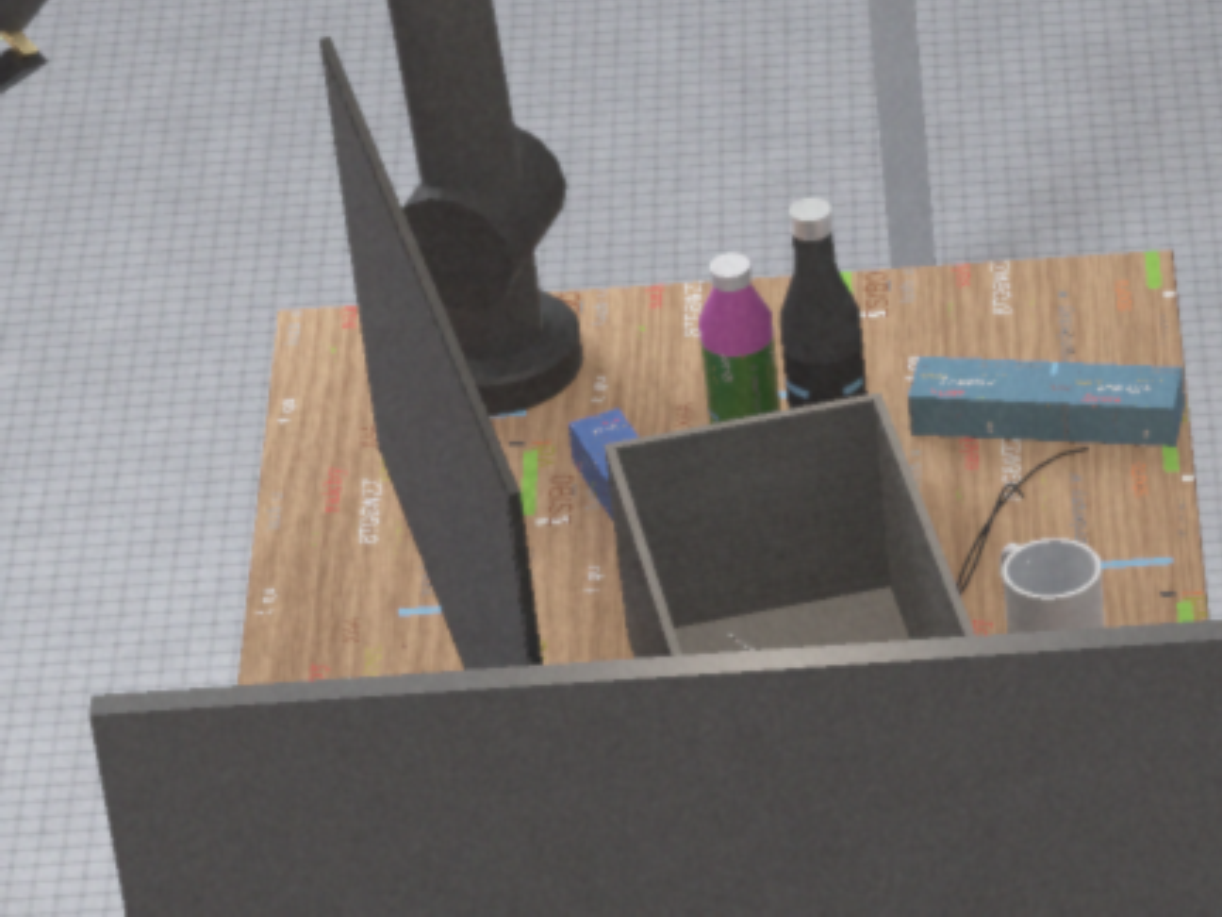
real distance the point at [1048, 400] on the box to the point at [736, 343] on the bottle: 0.24 meters
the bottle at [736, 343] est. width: 0.05 meters
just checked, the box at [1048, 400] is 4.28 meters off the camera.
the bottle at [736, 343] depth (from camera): 4.25 meters
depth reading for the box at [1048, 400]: 4.28 meters
